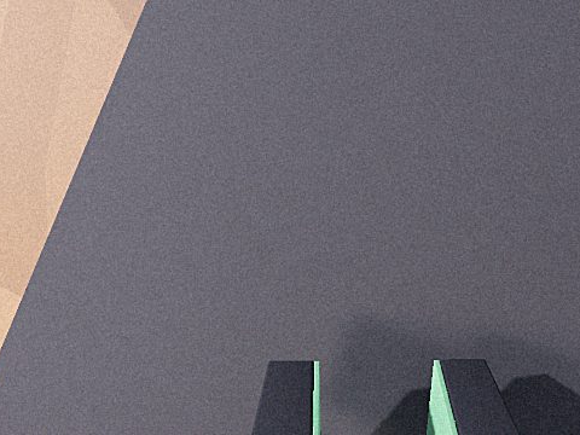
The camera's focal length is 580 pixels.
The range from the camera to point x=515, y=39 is 11.8 centimeters.
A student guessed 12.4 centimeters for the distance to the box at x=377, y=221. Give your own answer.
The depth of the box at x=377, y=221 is 13.2 centimeters.
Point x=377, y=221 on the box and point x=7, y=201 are 19.4 centimeters apart.
